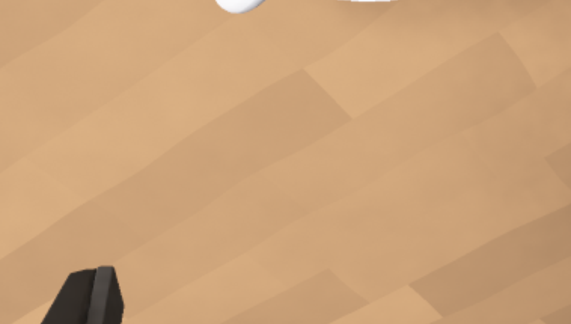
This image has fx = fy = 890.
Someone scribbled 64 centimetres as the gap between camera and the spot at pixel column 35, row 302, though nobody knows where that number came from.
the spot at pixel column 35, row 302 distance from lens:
47.2 centimetres
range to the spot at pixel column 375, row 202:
42.9 centimetres
